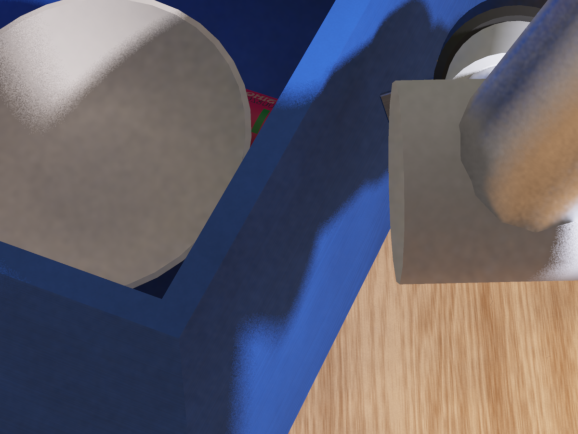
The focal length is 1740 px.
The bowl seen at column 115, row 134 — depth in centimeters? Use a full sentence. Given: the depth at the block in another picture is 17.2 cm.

The depth of the bowl seen at column 115, row 134 is 90.8 cm.

